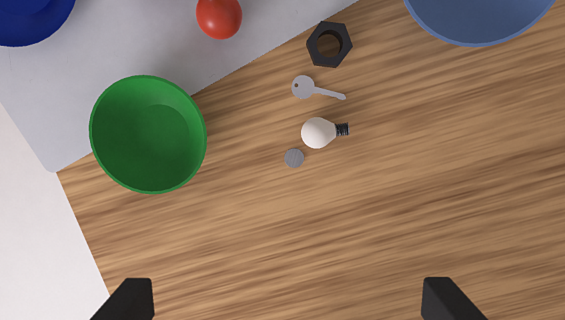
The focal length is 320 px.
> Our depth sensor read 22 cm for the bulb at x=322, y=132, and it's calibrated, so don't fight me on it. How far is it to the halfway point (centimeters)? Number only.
11
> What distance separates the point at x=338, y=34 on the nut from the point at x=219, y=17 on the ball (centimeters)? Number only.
8
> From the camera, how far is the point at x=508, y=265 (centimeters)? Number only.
26
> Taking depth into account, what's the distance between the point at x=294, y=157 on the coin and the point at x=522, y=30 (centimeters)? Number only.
17
